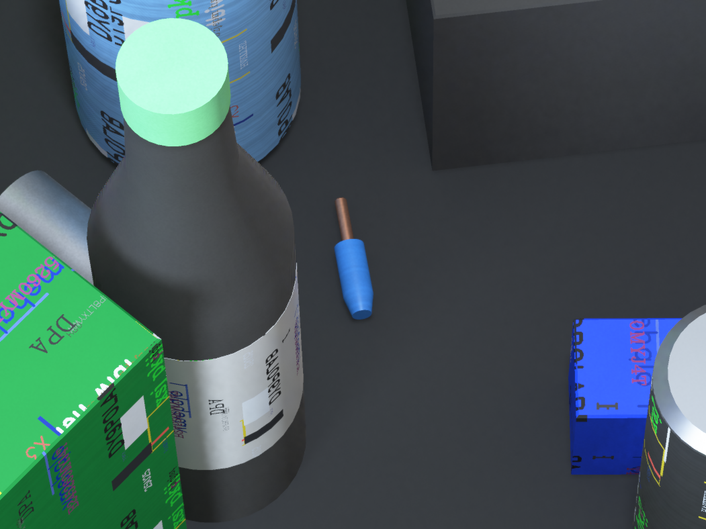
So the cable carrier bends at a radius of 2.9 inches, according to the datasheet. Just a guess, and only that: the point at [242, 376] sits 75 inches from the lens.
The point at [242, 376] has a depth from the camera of 42.7 inches.
